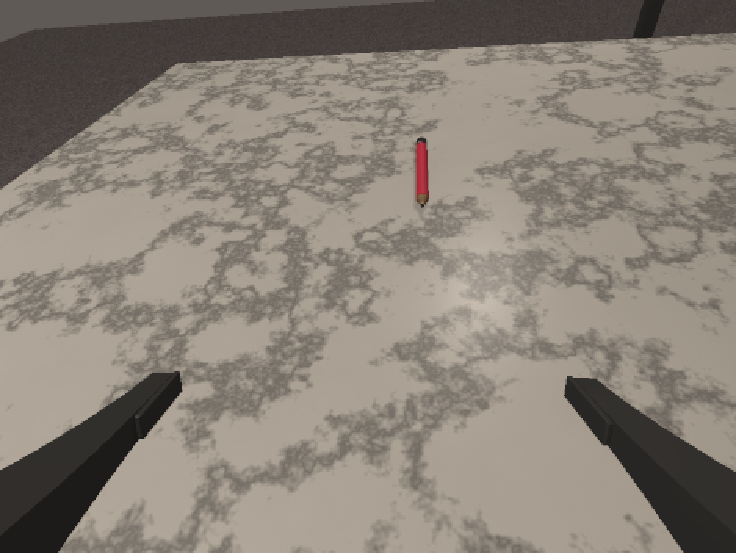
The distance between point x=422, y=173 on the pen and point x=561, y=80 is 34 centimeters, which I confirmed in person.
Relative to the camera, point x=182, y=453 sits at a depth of 24.7 centimeters.
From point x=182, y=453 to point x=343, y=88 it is 58.5 centimeters.
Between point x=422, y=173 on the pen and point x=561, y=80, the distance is 34 centimeters.
